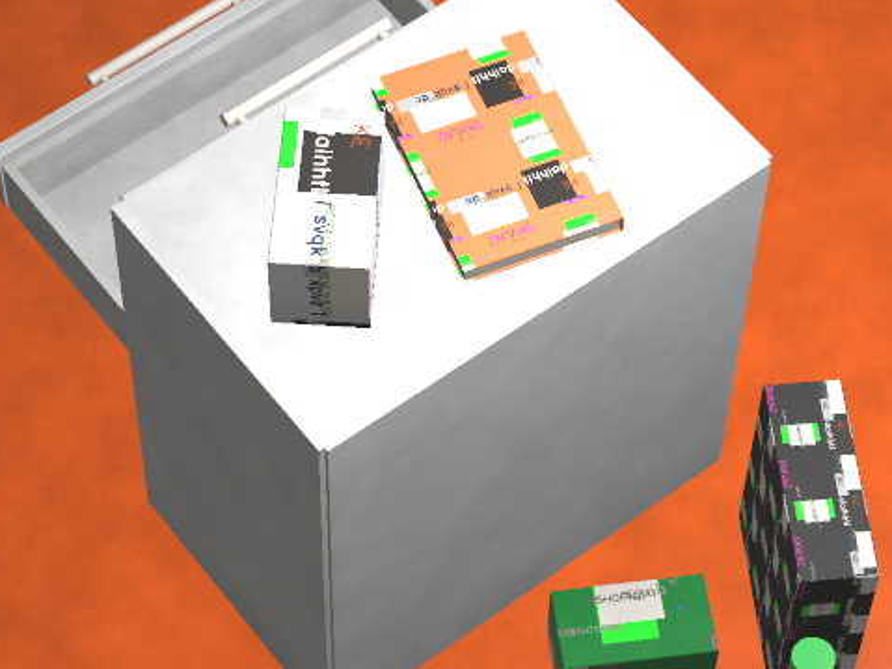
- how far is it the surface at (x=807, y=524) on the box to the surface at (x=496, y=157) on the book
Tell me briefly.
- It's about 0.37 m.
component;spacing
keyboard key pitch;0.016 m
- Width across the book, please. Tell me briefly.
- I'd put it at 0.12 m.
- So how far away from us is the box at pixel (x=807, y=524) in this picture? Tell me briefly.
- I'd say 2.34 m.
